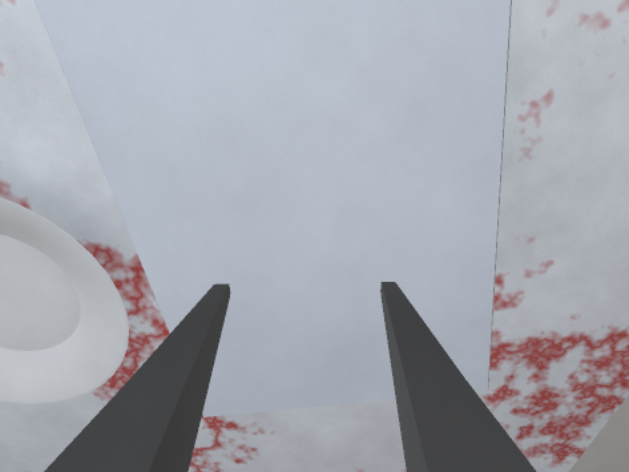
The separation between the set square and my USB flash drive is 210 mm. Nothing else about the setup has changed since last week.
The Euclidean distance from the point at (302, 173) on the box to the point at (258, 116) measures 31 mm.
